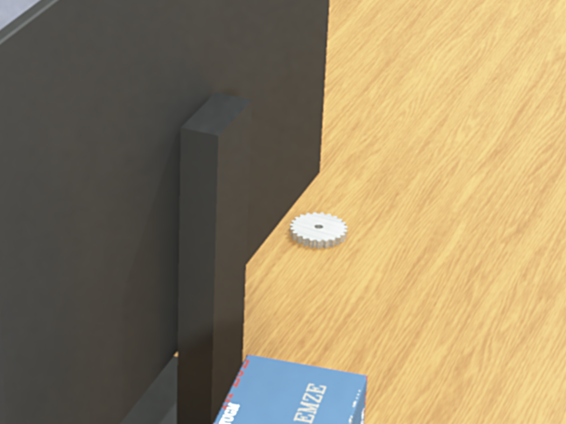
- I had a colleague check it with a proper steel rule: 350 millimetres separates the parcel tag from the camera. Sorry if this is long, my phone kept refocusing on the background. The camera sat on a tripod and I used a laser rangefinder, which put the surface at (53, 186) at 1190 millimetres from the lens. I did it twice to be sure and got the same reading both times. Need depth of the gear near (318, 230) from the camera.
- 1942 millimetres
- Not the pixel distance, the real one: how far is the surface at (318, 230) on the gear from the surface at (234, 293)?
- 458 millimetres
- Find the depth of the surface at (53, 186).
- 1190 millimetres
